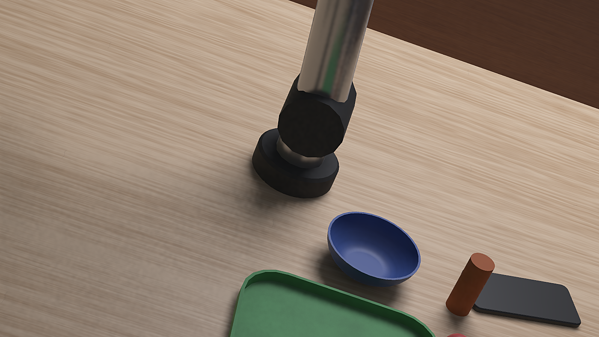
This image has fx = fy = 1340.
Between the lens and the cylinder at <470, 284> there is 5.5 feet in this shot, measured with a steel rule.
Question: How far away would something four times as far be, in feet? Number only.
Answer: 22

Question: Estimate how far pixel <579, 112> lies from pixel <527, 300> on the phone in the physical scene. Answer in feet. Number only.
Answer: 1.9

